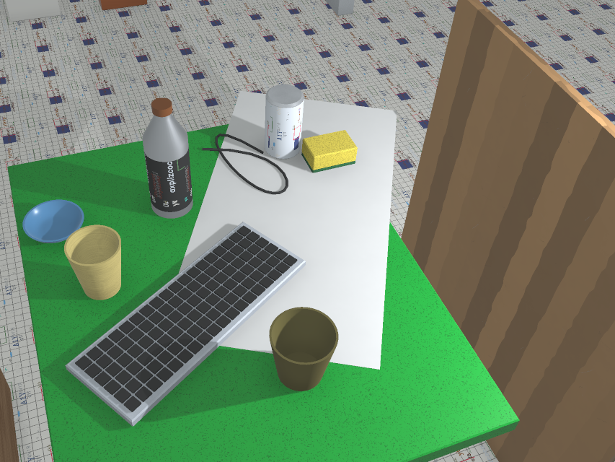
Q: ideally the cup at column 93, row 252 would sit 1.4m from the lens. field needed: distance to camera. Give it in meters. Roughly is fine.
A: 1.02m
